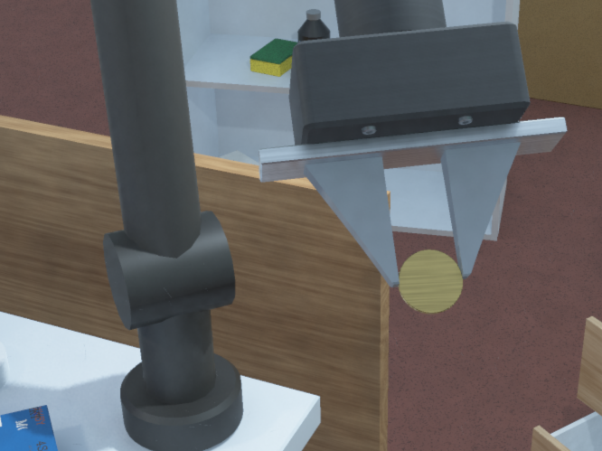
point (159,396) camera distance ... 34.2 inches
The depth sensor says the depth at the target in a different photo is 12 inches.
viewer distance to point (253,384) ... 37.1 inches
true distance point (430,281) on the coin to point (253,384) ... 21.2 inches
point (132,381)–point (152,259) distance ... 5.2 inches
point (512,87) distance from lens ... 16.2 inches
